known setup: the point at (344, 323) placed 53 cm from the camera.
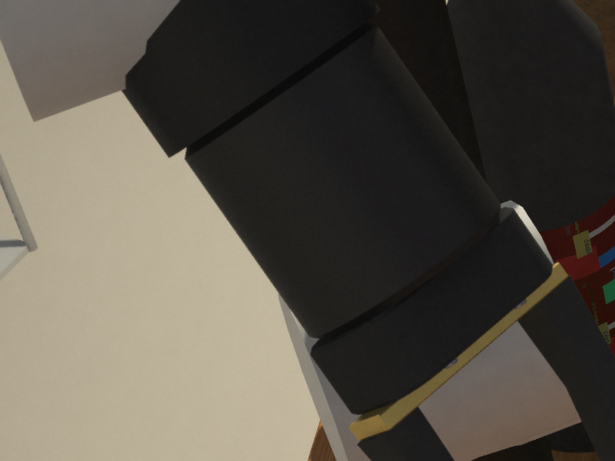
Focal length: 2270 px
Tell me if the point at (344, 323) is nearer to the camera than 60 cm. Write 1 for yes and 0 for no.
1
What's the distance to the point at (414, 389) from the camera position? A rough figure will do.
approx. 53 cm
